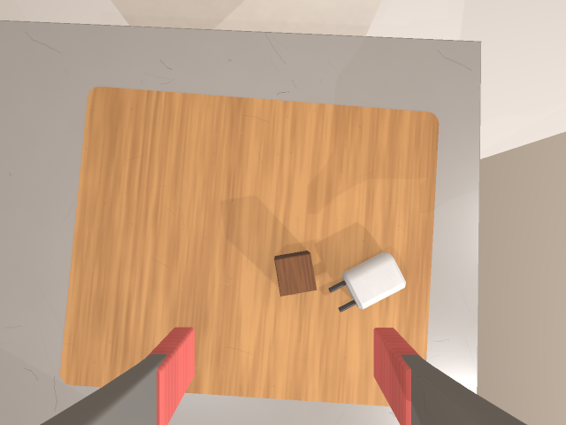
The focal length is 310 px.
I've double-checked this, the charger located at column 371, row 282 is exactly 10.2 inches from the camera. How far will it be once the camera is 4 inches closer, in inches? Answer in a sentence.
That comes to 6.2 inches.
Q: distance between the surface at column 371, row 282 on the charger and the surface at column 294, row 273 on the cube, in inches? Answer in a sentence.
Measured in 3D, the distance from the surface at column 371, row 282 on the charger to the surface at column 294, row 273 on the cube is 2.6 inches.
